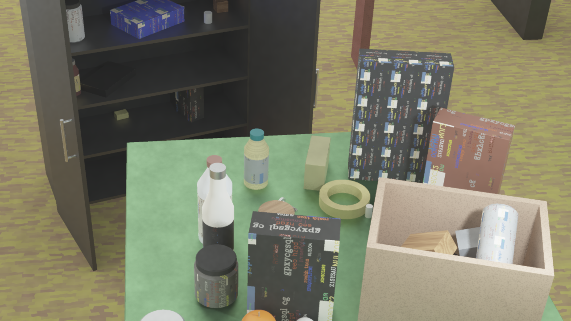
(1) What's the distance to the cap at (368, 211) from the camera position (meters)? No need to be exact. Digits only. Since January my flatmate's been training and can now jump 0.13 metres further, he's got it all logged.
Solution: 1.8
